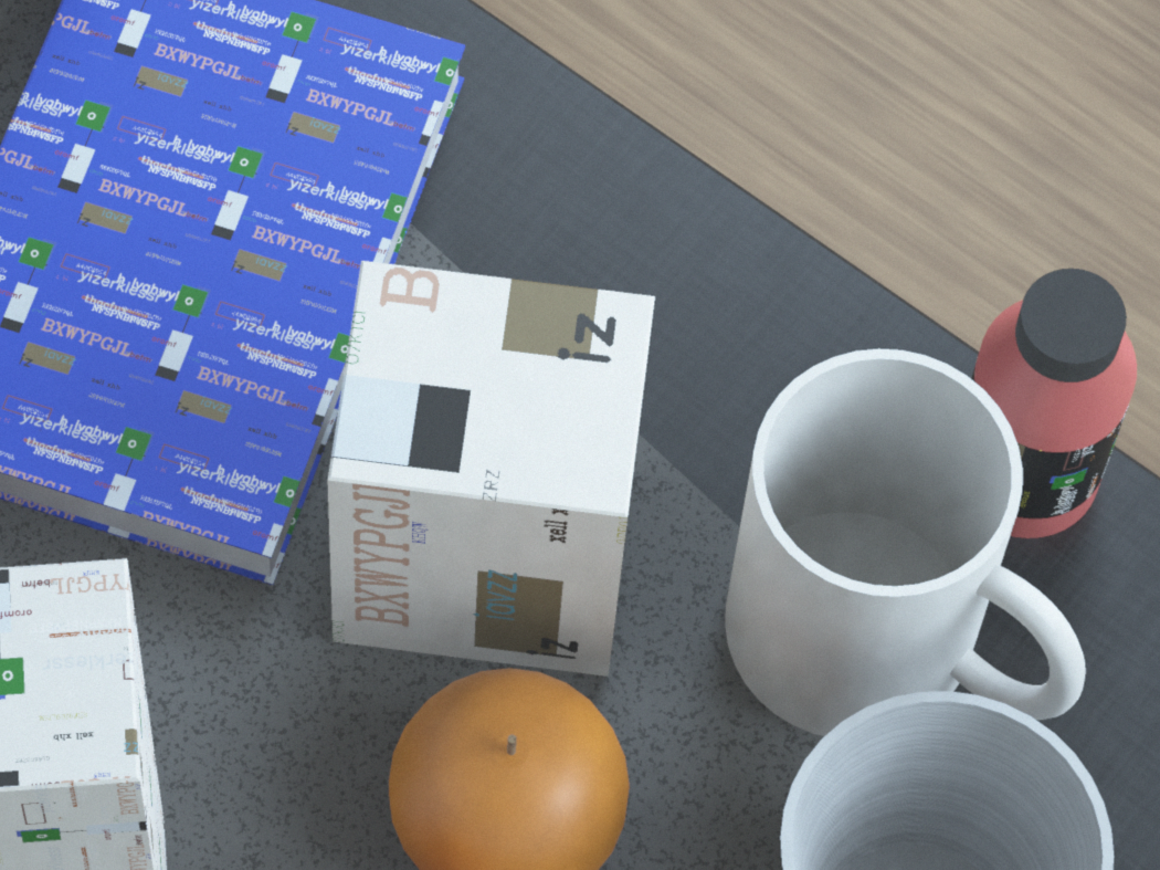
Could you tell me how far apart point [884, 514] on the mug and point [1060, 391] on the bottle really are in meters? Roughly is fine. 0.1
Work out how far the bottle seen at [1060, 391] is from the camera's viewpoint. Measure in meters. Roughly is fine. 1.3
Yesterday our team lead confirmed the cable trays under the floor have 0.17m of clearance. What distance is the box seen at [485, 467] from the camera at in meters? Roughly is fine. 1.2
